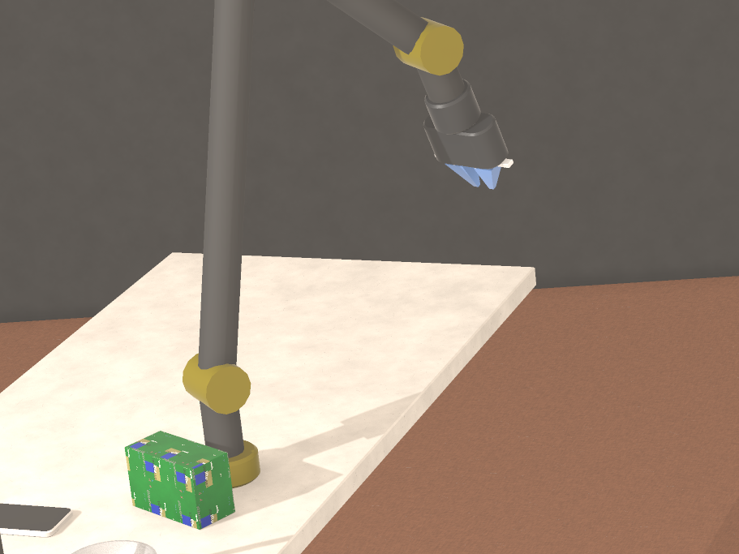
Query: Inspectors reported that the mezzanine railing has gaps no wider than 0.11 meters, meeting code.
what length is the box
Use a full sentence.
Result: The longest visible dimension of the box is 0.14 meters.
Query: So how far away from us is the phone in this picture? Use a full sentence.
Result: The phone is at a depth of 3.35 meters.
